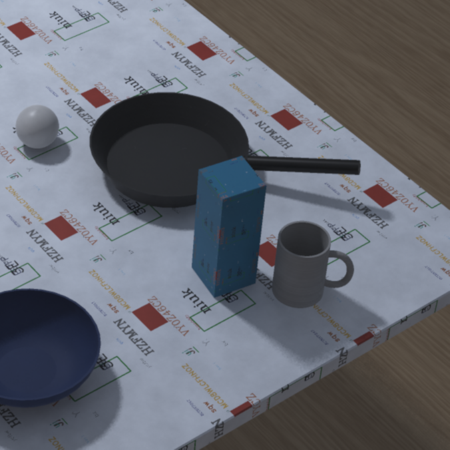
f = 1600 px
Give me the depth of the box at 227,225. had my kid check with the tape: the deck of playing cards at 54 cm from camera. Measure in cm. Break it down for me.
True span ≈ 9.2 cm
Edge pixels: (195, 224), (261, 229)
Span in pixels = sqrt((261 - 195)^2 + (229 - 224)^2) = 66 px
Distance = focal length * true span / span in pixels = 1600 * 9.2 / 66 = 223.0 cm
